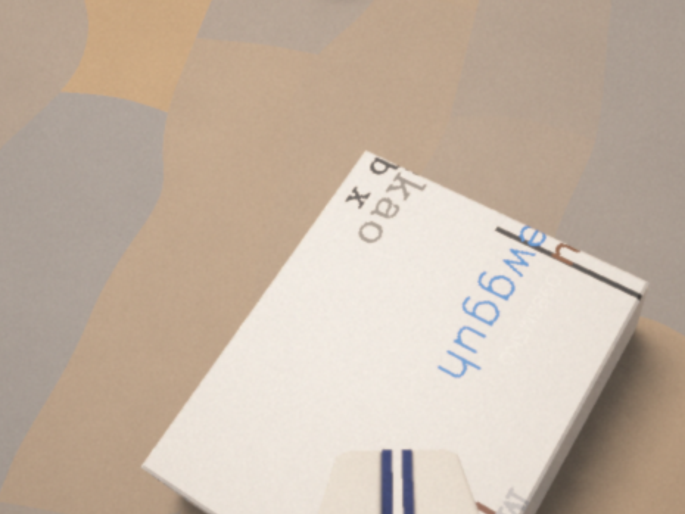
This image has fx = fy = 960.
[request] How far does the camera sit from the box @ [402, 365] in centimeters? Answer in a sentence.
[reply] Seen from the camera, the box @ [402, 365] lies at a depth of 22.9 centimetres.
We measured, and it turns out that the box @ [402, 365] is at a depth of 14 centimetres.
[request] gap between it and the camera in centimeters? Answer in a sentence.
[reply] The camera depth at the box @ [402, 365] is 14 centimetres.
